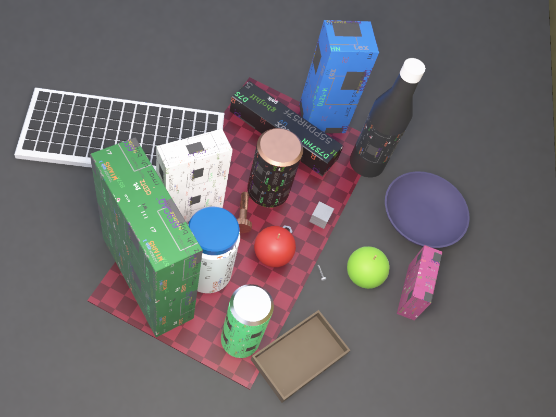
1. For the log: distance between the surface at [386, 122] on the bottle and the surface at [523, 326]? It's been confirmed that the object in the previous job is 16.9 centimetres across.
36.8 centimetres
